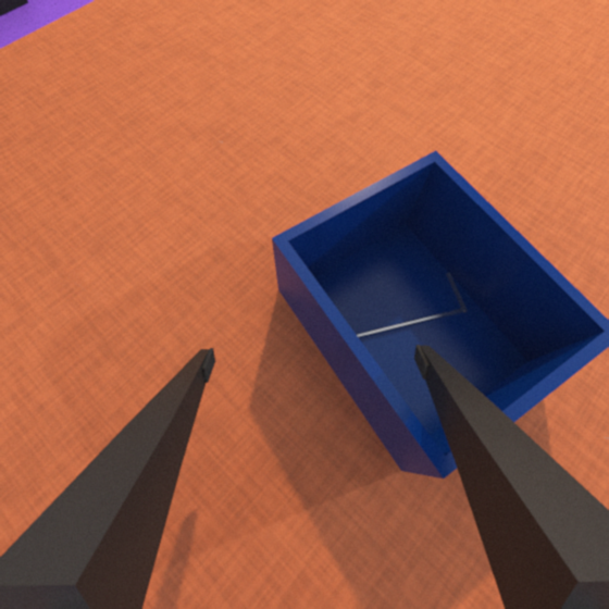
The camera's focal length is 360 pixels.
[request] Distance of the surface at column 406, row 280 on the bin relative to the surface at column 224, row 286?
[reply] 12.9 cm
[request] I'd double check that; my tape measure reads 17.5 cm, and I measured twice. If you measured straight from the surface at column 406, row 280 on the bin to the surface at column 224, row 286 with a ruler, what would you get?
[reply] 17.5 cm
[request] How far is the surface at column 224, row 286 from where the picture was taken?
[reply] 34.6 cm
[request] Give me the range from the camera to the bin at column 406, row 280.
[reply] 34.6 cm
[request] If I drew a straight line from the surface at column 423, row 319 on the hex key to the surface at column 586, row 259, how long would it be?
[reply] 18.9 cm
